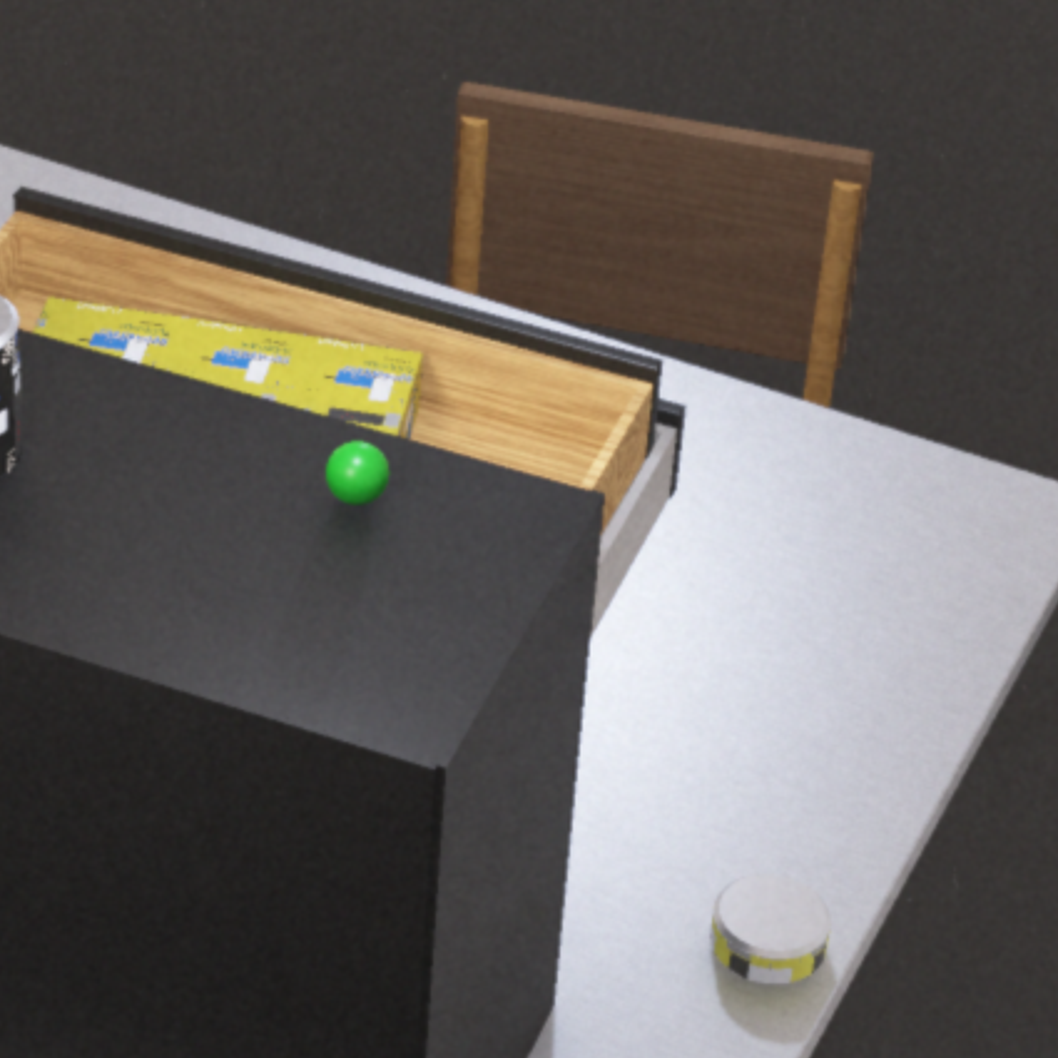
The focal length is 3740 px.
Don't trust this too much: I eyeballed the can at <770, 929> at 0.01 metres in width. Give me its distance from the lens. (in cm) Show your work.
Actual span ~ 8.3 cm
Opposite edges: (712, 920), (827, 937)
Apparent span = sqrt((827 - 712)**2 + (937 - 920)**2) = 116 px
Depth = focal length * actual span / apparent span = 3740 * 8.3 / 116 = 267.6 cm
